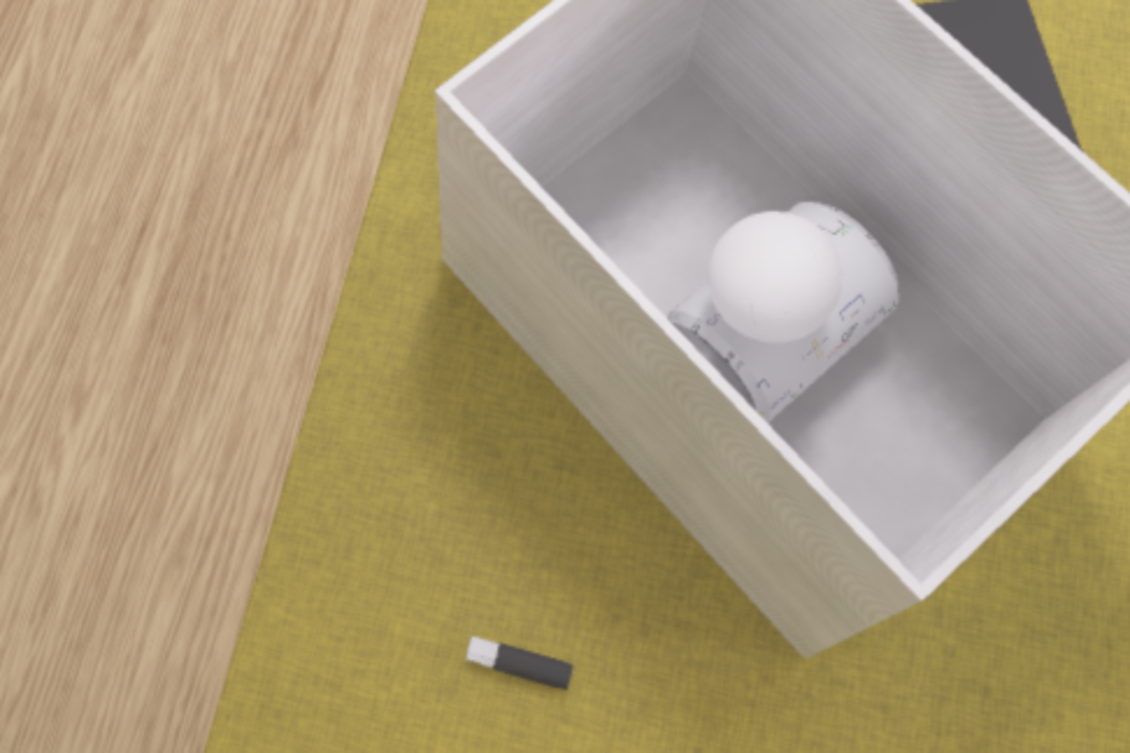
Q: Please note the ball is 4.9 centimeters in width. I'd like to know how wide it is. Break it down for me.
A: True size: about 4.9 cm, as given
So the width is 4.9 cm.
